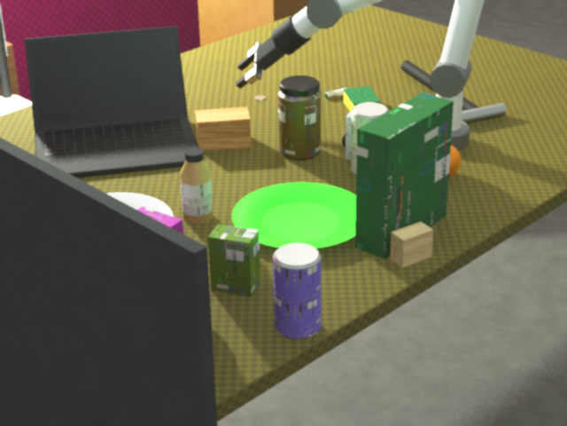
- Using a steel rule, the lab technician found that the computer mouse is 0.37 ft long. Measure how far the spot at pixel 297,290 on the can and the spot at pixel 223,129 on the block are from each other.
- 2.1 ft
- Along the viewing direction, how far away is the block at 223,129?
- 6.7 ft
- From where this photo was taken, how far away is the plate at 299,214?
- 6 ft
